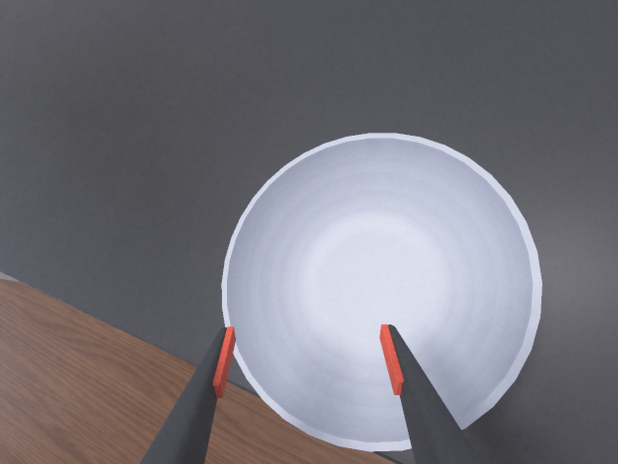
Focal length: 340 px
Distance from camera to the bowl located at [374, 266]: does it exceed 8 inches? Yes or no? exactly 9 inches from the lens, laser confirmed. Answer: Yes
